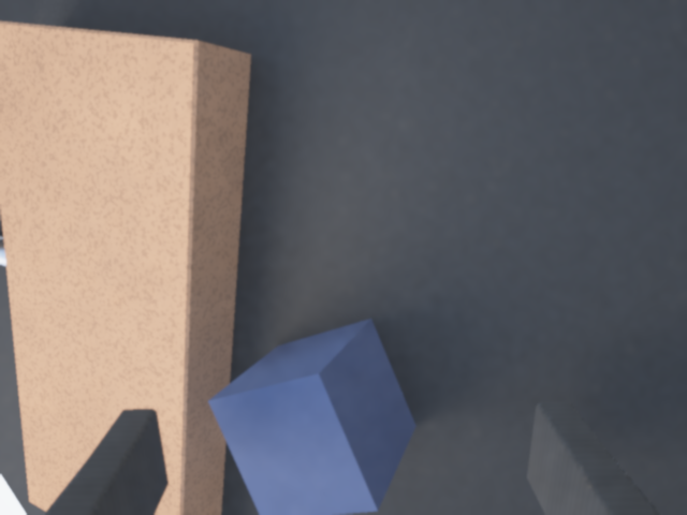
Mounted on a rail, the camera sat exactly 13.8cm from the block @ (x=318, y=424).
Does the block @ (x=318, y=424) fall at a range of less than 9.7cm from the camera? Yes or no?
No

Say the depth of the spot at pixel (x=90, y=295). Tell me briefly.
Depth: 18.6cm.

